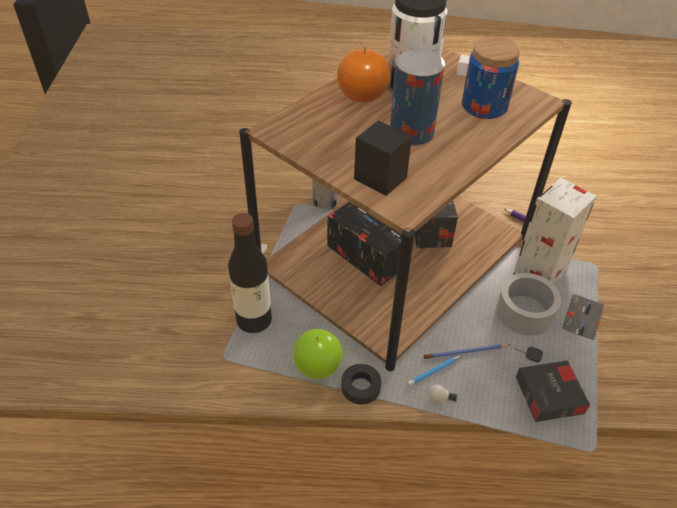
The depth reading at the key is 107.3 centimeters.
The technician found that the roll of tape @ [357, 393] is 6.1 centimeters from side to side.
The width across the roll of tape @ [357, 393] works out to 6.1 centimeters.
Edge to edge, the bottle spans 5.7 centimeters.
